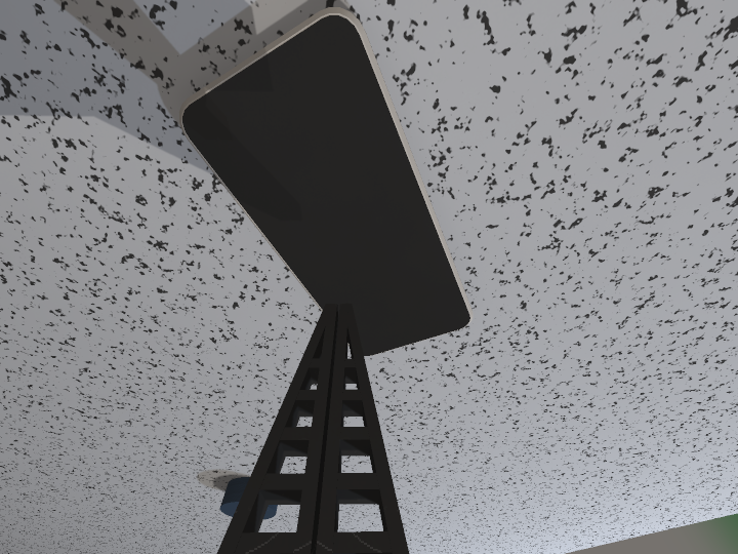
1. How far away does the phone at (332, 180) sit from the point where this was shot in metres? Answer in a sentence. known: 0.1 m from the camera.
It's 0.1 m.
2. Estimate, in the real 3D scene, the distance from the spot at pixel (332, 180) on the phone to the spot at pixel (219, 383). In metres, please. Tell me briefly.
Straight line: 0.142 m.
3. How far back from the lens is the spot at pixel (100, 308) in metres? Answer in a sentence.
That's 0.144 m.
